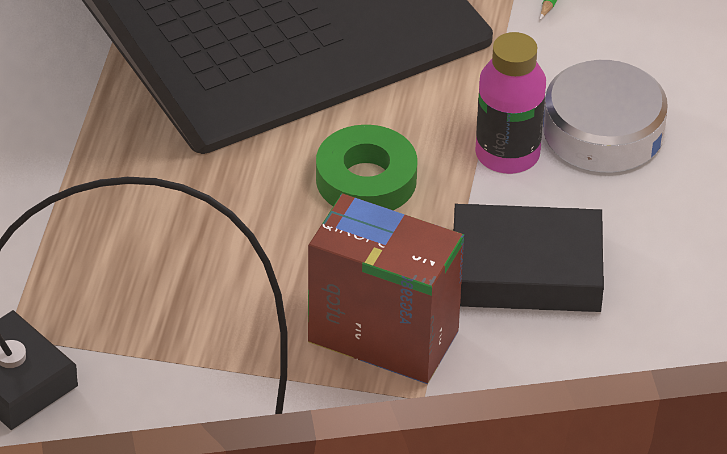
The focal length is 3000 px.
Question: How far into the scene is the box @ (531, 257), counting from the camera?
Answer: 1.99m.

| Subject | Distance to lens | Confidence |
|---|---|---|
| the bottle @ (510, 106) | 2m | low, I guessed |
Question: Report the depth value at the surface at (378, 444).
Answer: 1.52m.

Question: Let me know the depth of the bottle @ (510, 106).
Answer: 2.03m.

